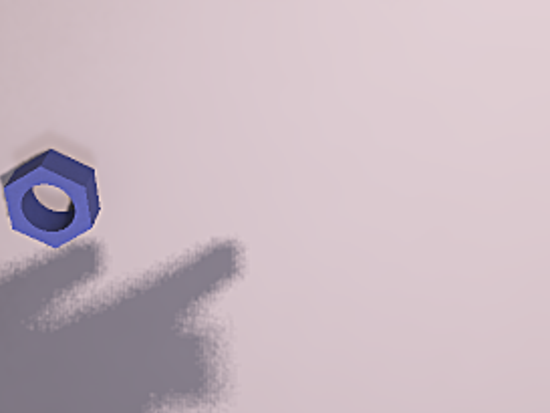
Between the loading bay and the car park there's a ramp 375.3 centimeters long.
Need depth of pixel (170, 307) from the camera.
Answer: 26.9 centimeters
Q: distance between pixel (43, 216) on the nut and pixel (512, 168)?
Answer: 11.6 centimeters
